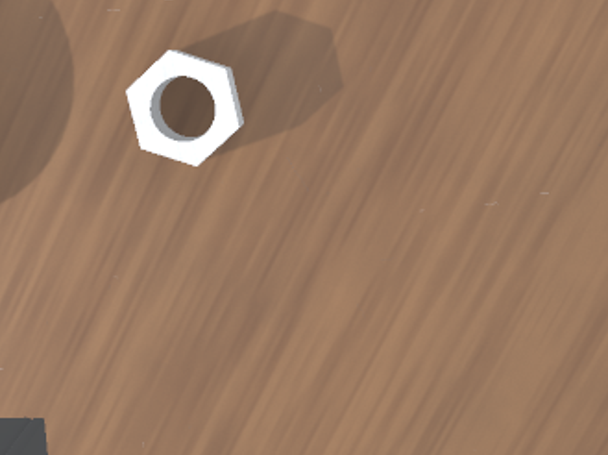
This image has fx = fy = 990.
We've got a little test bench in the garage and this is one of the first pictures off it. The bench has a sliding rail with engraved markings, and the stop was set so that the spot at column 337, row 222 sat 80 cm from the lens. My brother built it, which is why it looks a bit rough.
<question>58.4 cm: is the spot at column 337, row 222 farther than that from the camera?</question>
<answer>Yes.</answer>
